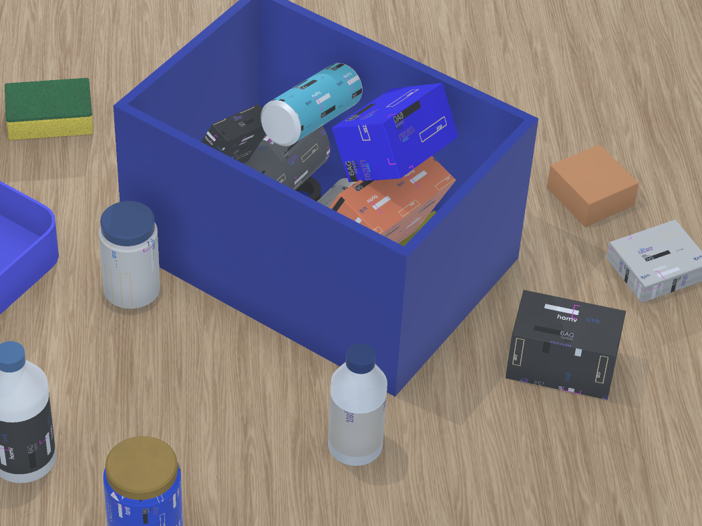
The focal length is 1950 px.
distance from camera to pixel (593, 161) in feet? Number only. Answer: 7.7
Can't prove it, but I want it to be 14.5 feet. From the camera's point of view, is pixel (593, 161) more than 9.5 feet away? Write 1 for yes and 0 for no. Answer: 0
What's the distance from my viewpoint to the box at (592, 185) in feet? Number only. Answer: 7.6
